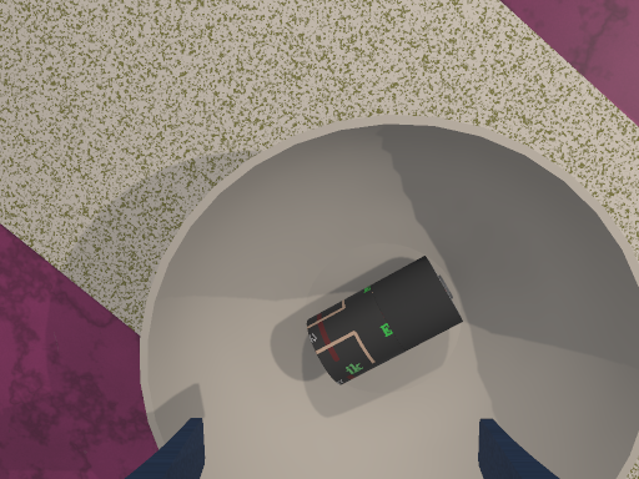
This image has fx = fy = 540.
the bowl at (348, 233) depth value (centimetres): 25
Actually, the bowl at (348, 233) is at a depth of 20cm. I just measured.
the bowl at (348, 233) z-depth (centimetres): 20
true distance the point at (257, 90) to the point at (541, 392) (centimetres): 14.8
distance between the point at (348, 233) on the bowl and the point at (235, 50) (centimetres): 7.9
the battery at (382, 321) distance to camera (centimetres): 18
